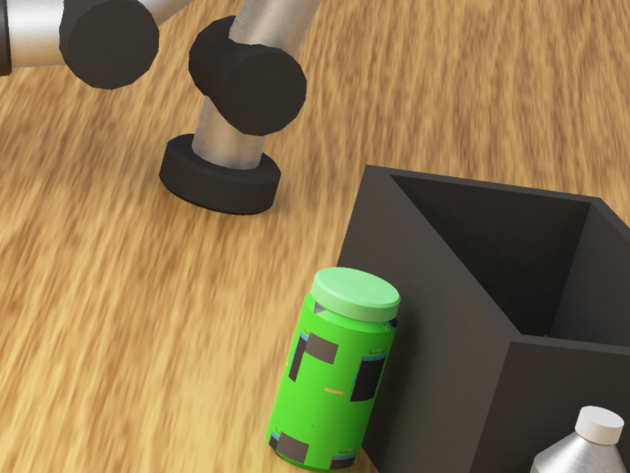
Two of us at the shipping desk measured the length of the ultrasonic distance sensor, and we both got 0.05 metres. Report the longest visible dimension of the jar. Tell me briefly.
around 0.15 metres
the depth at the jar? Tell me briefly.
I'd say 2.14 metres.
